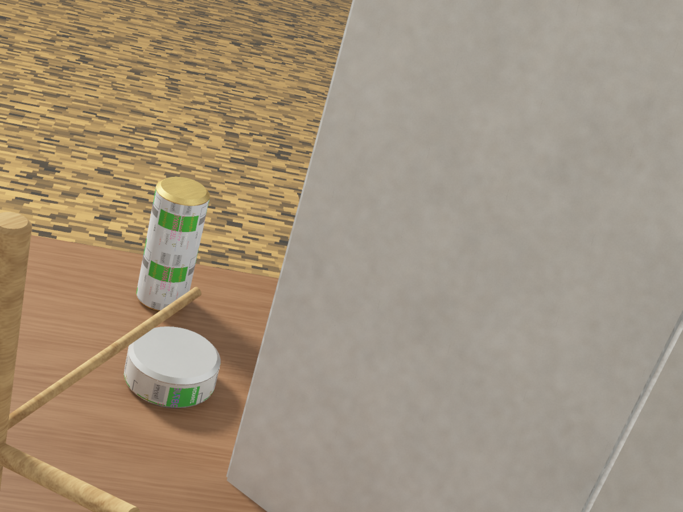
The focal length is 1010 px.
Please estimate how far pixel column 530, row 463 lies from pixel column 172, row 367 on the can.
~367 millimetres

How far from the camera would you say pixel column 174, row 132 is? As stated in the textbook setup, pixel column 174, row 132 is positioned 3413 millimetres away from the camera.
The depth is 3413 millimetres.

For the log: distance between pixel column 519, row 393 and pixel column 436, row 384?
I get 63 millimetres.

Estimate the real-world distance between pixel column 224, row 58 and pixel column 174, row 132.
831 millimetres

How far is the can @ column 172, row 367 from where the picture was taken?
It's 908 millimetres away.

